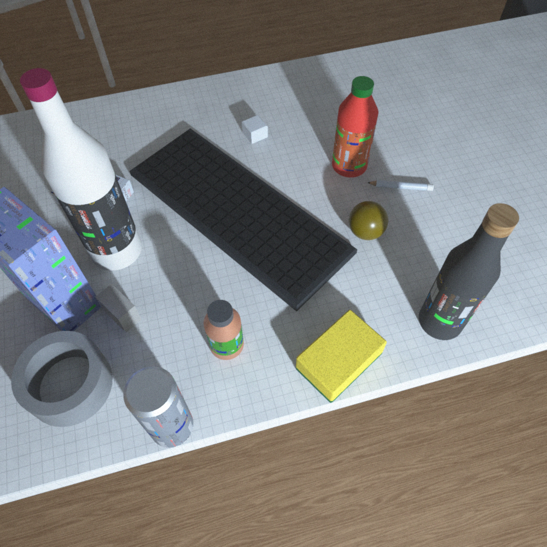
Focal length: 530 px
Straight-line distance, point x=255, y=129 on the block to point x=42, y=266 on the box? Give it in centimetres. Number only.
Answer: 42.3
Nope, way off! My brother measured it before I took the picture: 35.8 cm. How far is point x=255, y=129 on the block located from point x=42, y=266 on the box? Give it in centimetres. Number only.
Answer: 35.8
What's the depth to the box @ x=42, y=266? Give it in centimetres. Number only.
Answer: 50
